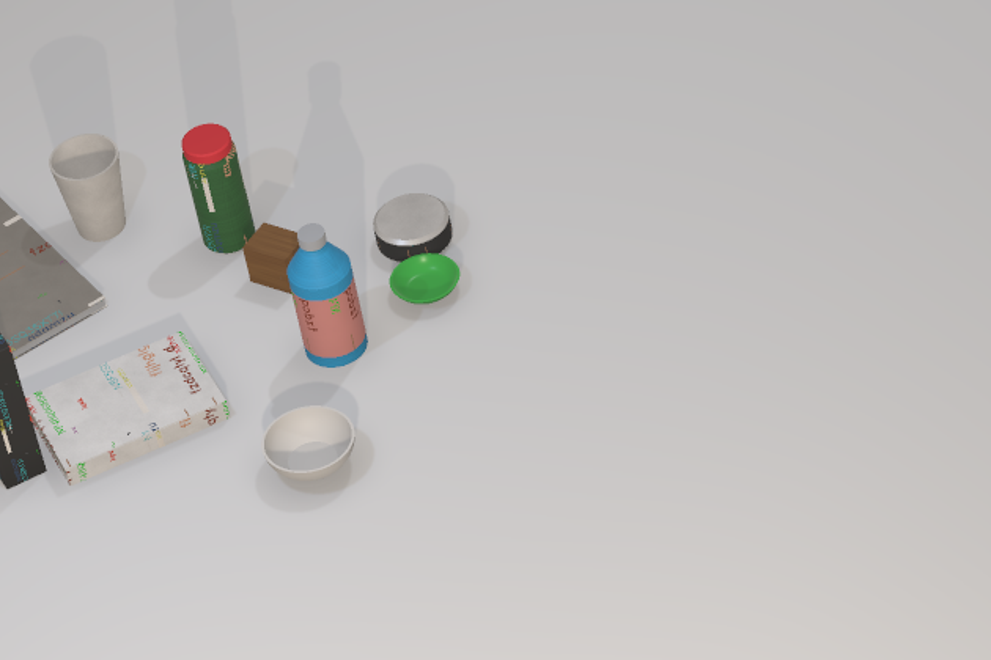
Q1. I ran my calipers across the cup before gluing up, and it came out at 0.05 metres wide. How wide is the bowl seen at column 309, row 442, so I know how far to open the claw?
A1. 0.07 metres

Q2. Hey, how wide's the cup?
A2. 0.05 metres

